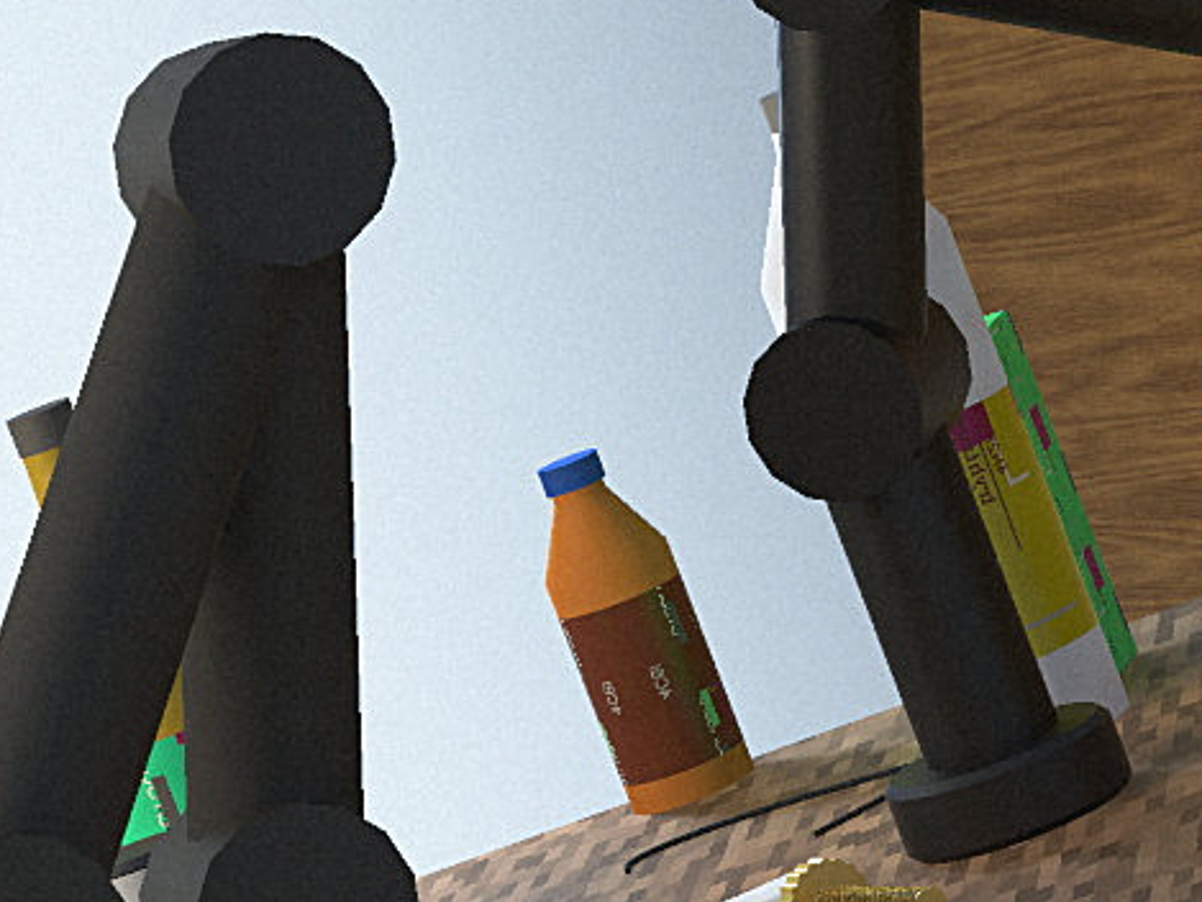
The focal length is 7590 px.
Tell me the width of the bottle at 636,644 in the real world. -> 0.06 metres.
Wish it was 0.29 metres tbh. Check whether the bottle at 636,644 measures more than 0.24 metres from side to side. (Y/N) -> N.
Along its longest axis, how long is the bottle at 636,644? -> 0.17 metres.
